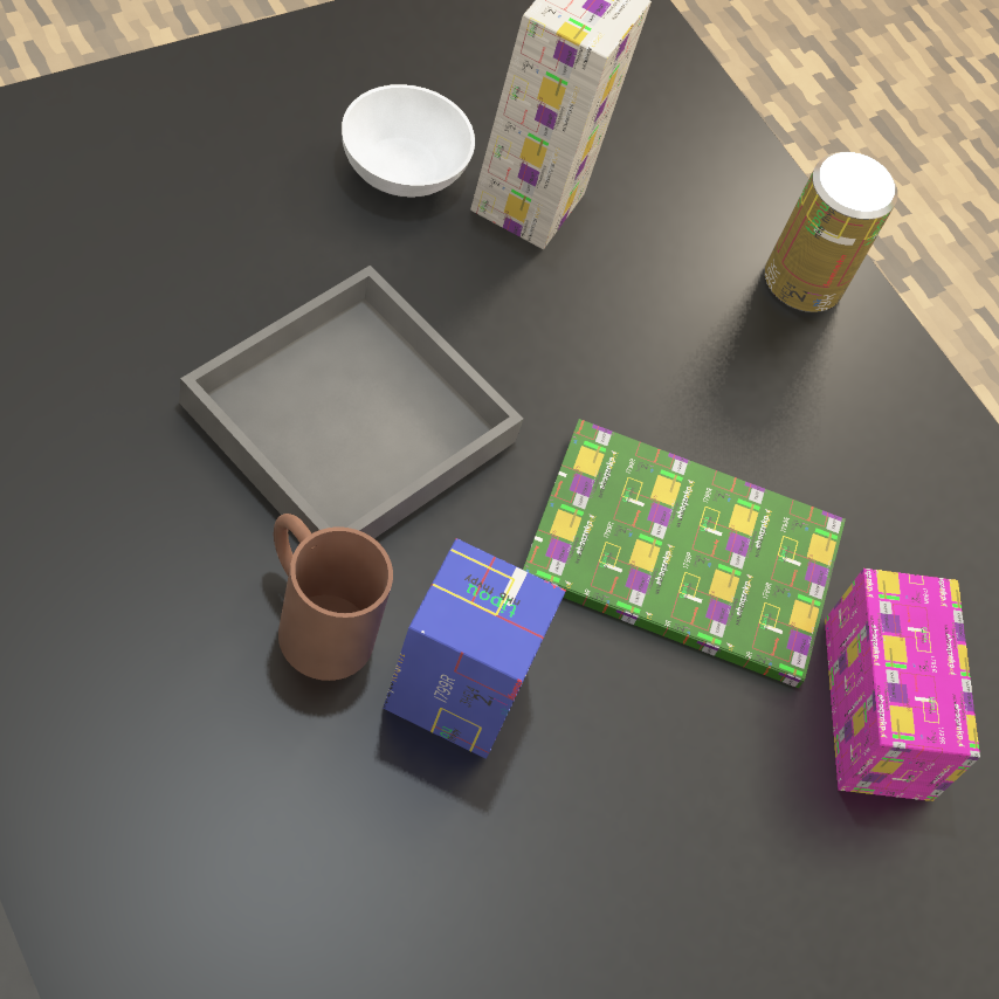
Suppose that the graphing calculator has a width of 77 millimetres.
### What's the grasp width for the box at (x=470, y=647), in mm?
76

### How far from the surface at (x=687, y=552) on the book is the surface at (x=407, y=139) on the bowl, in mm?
428

